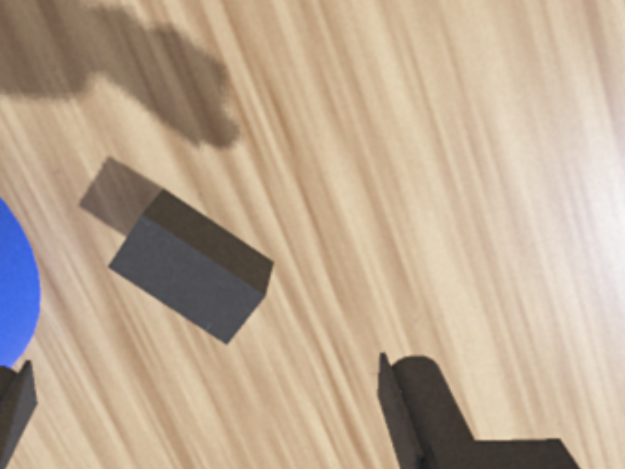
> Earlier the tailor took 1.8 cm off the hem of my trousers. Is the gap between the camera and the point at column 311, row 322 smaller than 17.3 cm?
no
